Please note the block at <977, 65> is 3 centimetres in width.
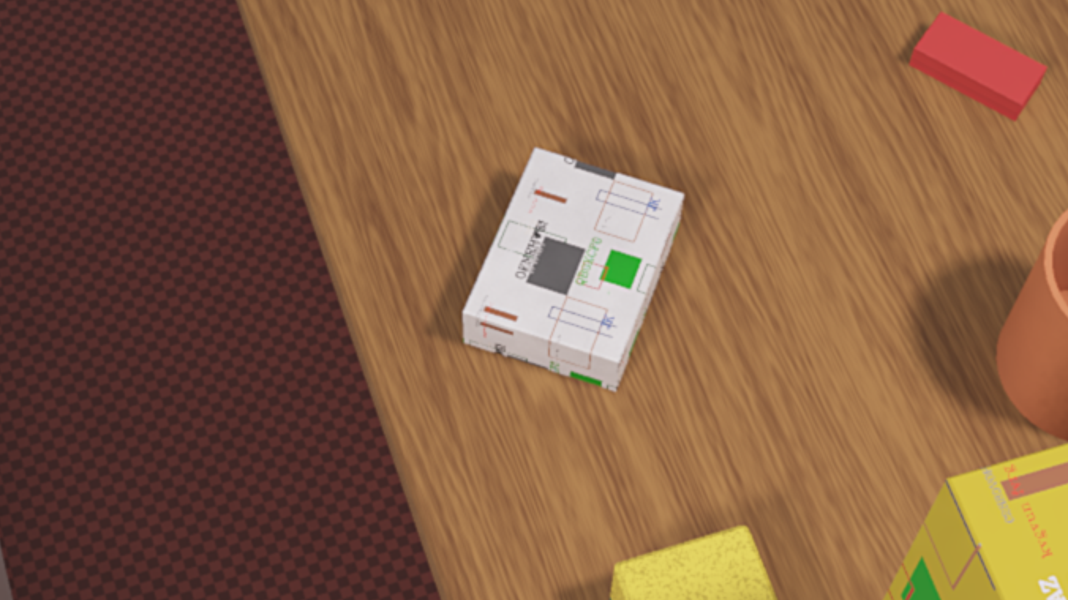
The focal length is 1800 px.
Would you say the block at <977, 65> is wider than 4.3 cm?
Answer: No.
